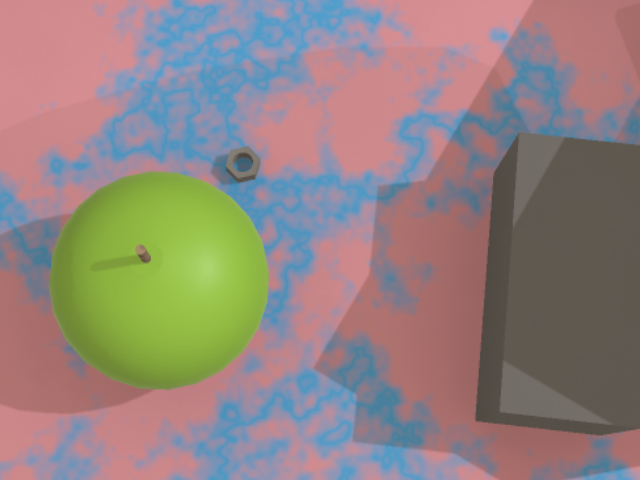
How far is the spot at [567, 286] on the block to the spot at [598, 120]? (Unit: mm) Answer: 76
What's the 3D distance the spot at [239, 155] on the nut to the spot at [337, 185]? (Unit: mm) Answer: 32
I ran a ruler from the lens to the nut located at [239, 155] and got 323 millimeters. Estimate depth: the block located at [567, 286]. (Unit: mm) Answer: 279
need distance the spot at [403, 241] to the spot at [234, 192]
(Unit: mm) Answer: 55
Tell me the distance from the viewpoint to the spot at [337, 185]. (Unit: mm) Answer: 324
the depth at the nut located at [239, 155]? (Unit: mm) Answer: 323
